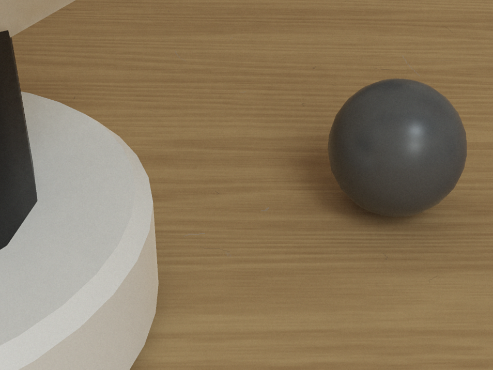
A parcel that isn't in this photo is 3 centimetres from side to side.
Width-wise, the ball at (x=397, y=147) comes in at 4 centimetres.
